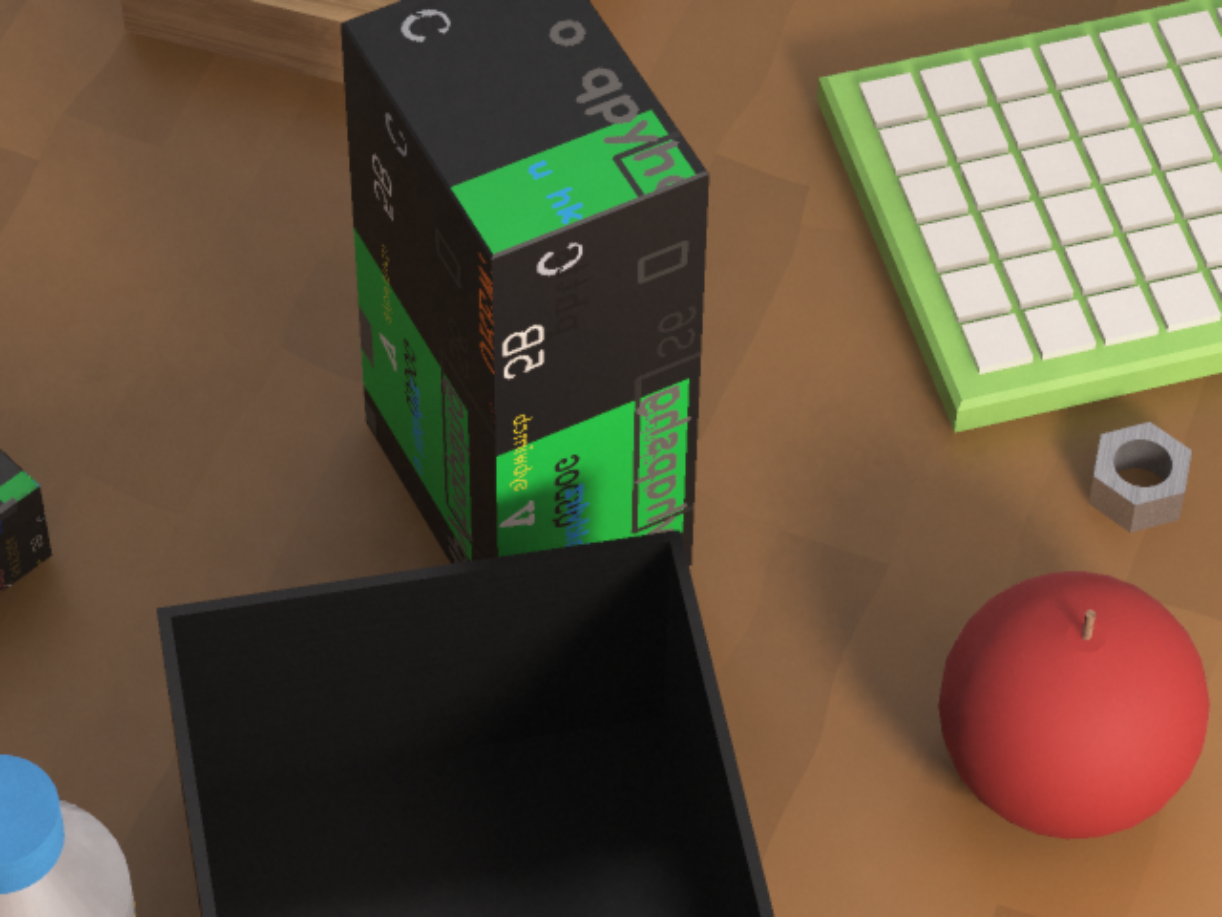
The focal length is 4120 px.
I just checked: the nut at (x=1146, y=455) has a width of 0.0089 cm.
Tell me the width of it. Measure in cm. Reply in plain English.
I think there's been a mix-up: it looks like 2.5 cm, not 0.0089 cm.
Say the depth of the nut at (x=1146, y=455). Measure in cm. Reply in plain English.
116.2 cm, roughly.
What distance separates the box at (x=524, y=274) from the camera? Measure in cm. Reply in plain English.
I'd estimate 100.3 cm.
